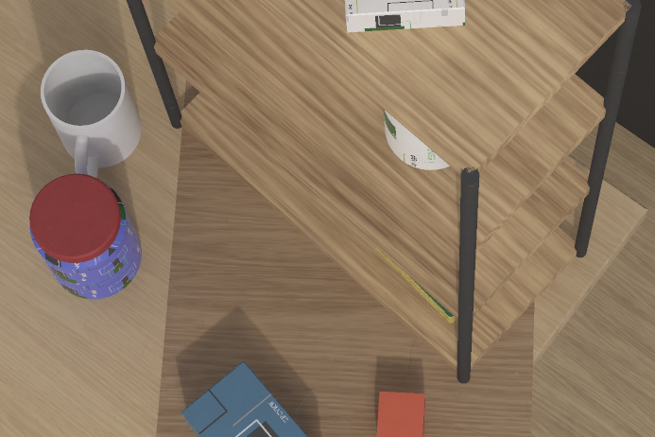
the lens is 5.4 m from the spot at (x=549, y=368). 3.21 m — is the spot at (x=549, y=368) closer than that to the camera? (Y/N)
N
